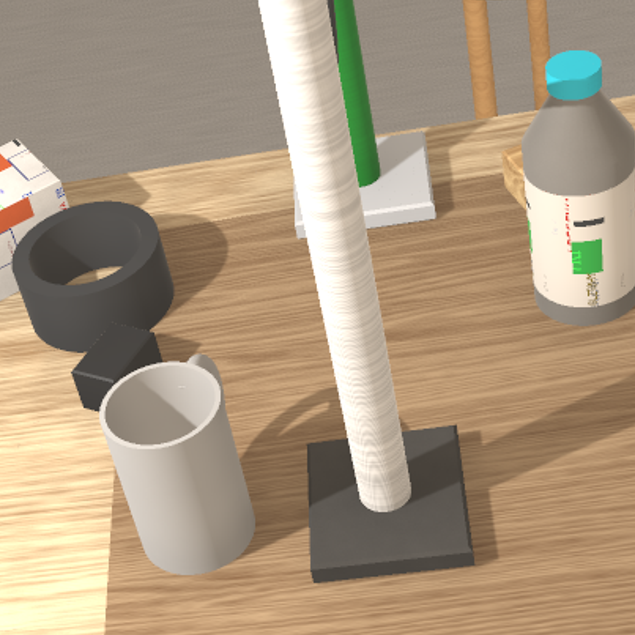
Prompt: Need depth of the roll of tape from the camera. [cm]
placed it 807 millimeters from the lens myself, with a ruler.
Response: 80.7 centimeters

